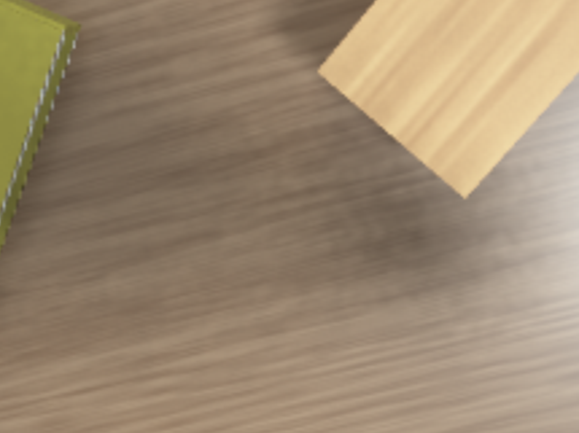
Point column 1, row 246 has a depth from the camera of 241 mm.
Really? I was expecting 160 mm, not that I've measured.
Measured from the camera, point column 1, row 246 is 241 mm away.
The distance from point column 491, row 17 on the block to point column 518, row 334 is 75 mm.
